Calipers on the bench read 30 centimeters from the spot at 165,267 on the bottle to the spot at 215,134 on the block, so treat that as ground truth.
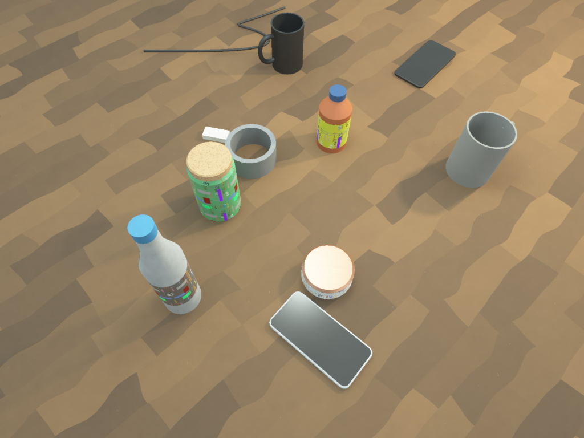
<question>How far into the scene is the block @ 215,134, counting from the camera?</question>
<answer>67.2 centimeters.</answer>
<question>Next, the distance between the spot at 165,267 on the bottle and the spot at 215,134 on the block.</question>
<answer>30 centimeters.</answer>
